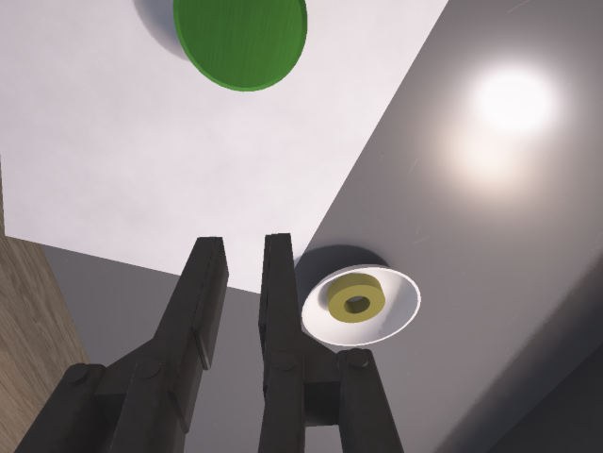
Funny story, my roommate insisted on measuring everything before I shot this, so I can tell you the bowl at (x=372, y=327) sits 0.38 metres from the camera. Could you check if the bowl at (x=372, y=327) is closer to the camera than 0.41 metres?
yes
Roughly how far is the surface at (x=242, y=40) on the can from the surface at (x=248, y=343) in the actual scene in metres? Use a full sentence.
The vector from the surface at (x=242, y=40) on the can to the surface at (x=248, y=343) has a length of 0.318 metres.
